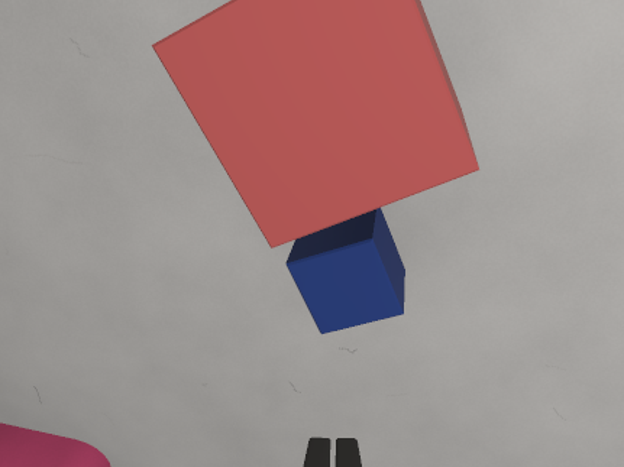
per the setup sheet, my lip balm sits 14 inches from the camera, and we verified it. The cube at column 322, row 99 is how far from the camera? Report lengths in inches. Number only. 4.2
